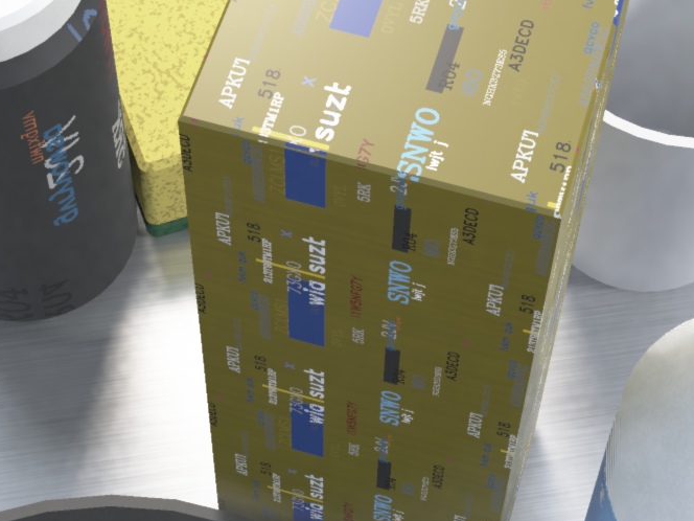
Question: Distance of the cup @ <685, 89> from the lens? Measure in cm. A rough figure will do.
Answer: ~58 cm

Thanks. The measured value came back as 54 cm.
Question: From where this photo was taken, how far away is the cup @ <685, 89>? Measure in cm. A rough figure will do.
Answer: 54 cm

